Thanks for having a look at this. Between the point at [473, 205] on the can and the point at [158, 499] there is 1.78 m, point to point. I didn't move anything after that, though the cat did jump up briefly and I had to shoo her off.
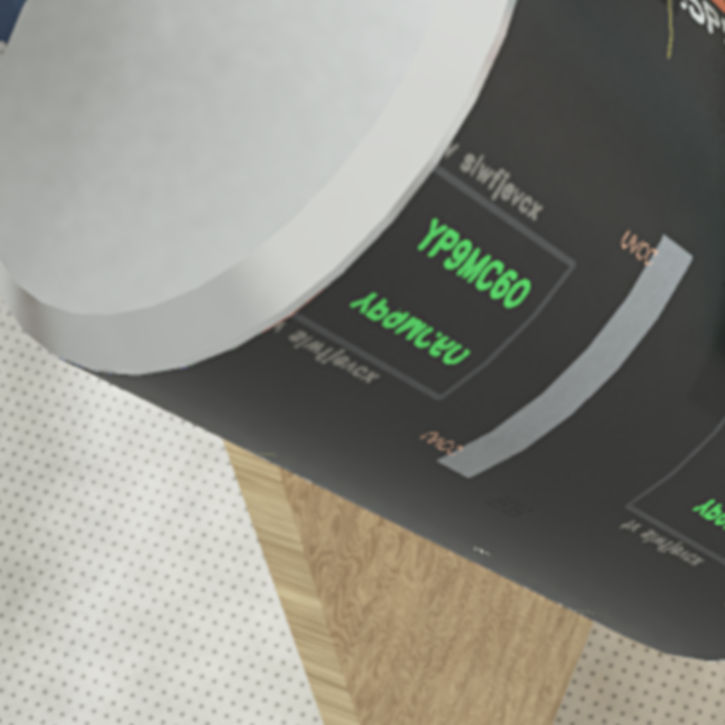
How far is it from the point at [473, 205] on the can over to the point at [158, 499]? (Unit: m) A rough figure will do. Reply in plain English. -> 1.78 m
